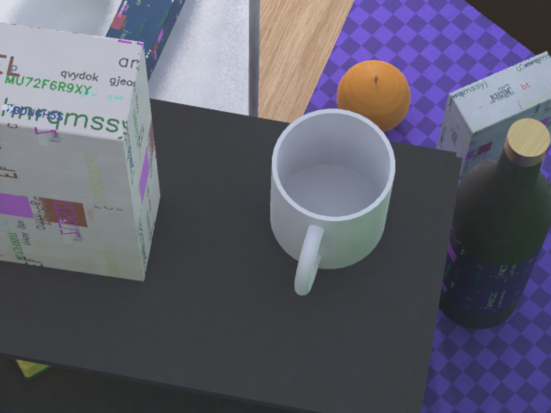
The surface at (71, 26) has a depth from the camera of 62.7 inches.
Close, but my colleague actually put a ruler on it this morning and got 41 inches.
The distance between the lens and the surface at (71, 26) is 41 inches.
